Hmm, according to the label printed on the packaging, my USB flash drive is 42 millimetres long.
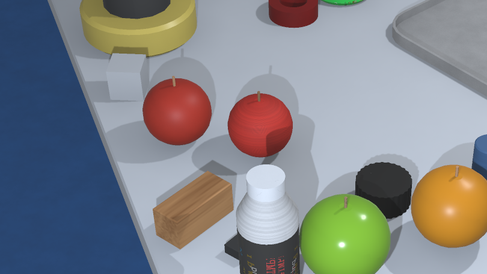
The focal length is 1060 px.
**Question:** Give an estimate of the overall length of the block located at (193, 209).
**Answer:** 78 millimetres, roughly.

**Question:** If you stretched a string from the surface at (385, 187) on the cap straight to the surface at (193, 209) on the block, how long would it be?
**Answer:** roughly 173 millimetres

